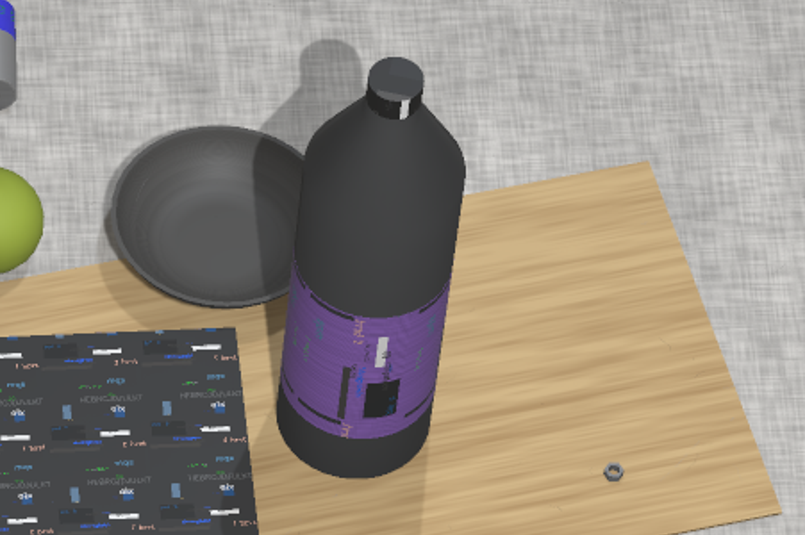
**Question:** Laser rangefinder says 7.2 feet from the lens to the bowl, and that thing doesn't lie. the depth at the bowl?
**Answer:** 7.2 feet

